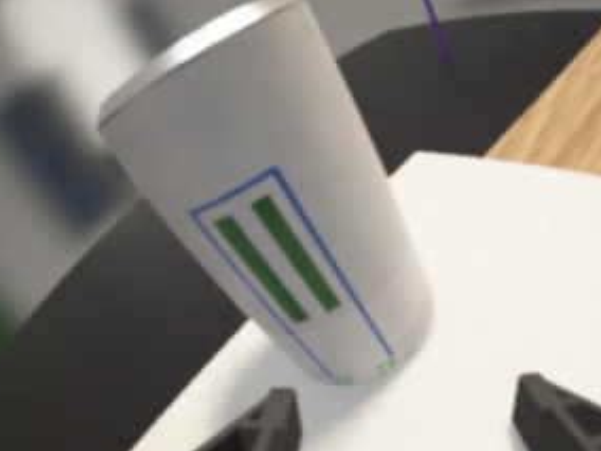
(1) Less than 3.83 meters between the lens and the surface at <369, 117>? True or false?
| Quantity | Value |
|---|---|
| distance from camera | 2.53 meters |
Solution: True
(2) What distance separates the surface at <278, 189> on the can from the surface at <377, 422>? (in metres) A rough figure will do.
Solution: 0.09 meters
